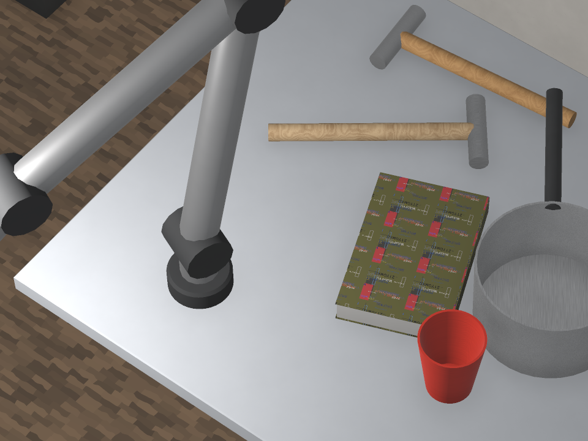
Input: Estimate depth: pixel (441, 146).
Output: 3.2 m.
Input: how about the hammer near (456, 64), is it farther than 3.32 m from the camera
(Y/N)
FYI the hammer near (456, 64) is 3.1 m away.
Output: N.
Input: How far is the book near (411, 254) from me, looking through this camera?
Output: 2.91 m.
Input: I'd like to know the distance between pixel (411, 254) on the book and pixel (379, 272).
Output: 0.05 m.
